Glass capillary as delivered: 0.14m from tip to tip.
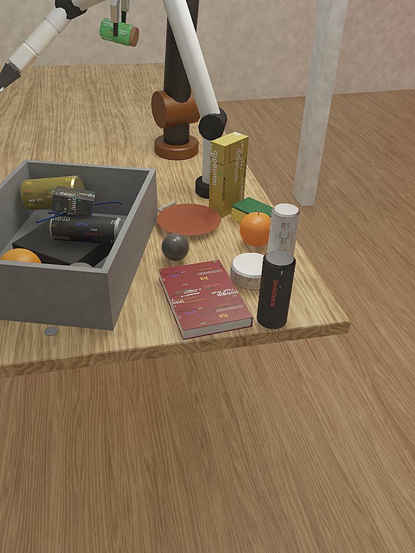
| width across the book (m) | 0.13 |
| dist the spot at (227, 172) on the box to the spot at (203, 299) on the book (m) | 0.36 |
